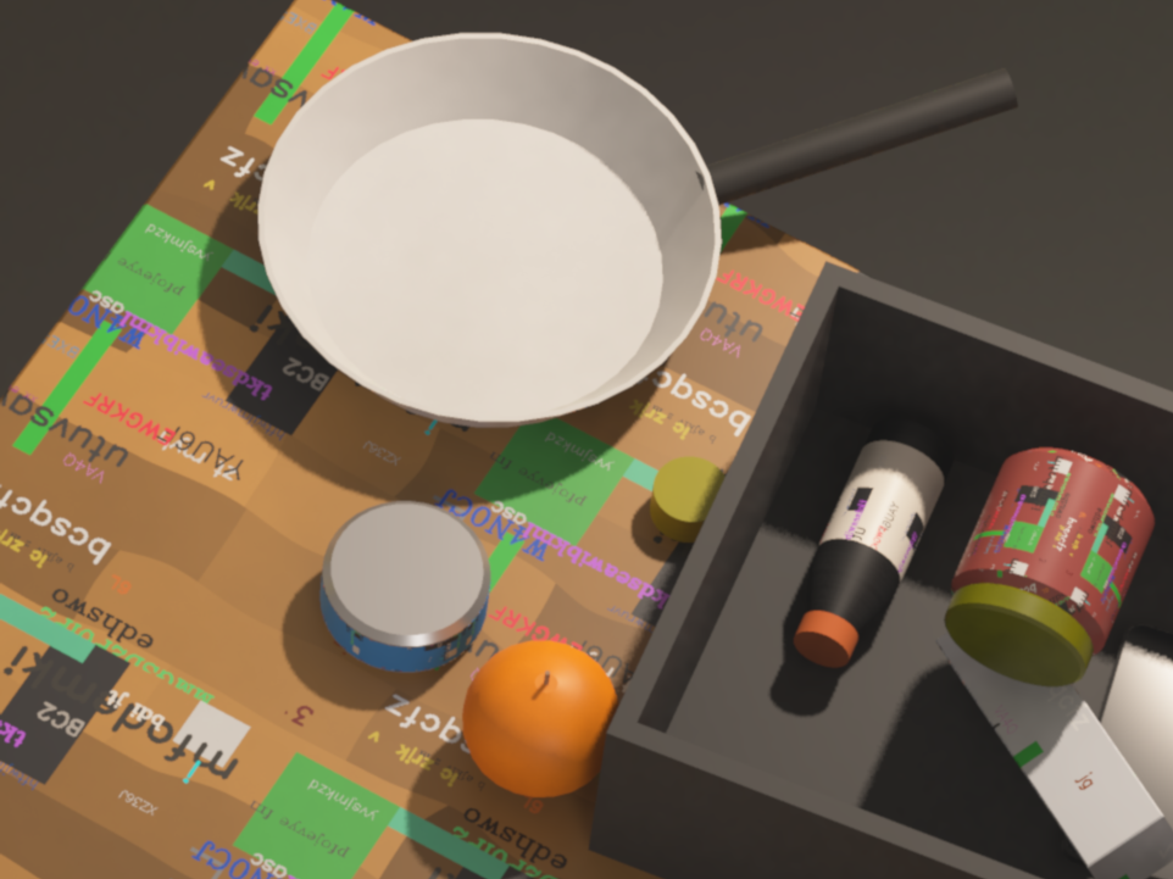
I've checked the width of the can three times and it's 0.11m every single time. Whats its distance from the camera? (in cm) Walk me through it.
True size = 11.0 cm (as stated)
Endpoints: (322, 576), (488, 597)
Size in the image = sqrt((488 - 322)**2 + (597 - 576)**2) = 167 px
Focal length ~ 7360 px
Depth = focal length * true size / size in the image = 7360 * 11.0 / 167 = 484.8 cm
